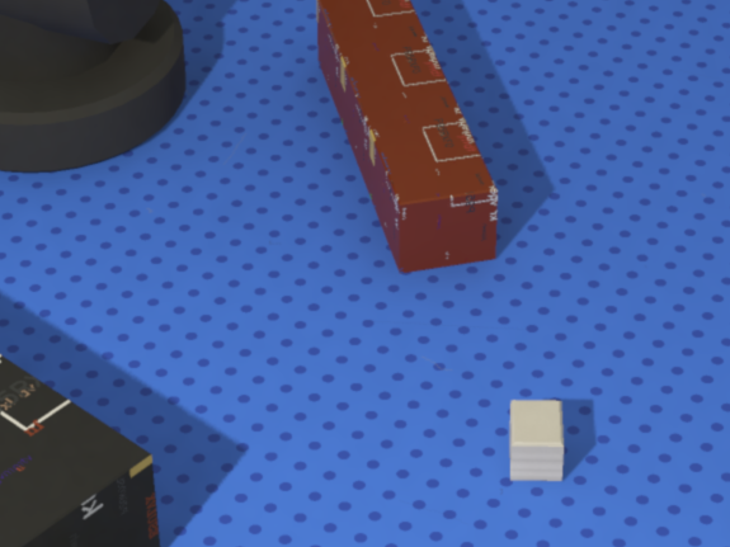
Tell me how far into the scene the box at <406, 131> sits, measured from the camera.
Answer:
Close to 106.1 cm.
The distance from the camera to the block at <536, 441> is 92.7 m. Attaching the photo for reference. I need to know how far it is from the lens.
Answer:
It looks closer to 92.7 cm, so I'd double-check that 92.7 m.
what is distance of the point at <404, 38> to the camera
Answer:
Close to 112.1 cm.
